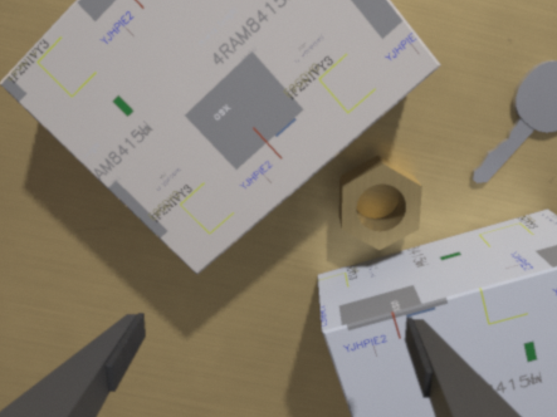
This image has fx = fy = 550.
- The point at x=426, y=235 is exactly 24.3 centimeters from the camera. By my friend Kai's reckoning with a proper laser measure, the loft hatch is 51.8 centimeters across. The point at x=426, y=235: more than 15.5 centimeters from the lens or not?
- yes
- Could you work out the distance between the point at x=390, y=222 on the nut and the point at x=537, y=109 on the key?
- Straight line: 7.5 centimeters.
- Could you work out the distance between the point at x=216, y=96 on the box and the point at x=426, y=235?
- 11.5 centimeters
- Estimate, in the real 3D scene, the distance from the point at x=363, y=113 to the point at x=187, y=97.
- I get 6 centimeters.
